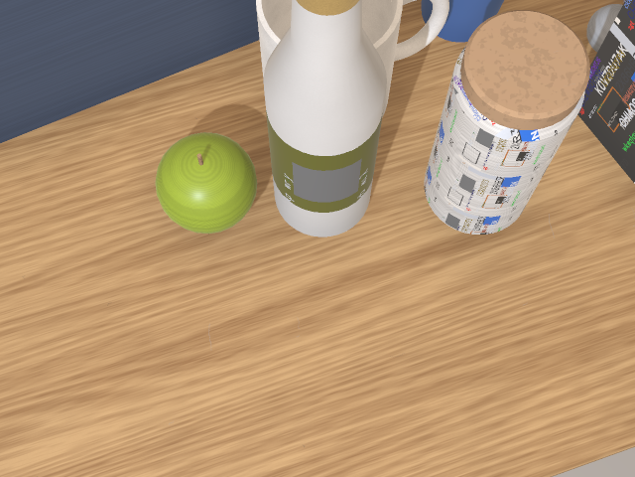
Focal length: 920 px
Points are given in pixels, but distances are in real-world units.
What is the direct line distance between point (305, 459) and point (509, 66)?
24.3 cm
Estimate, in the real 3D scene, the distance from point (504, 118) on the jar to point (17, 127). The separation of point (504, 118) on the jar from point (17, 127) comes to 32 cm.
32 cm
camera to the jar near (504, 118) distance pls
43.8 cm
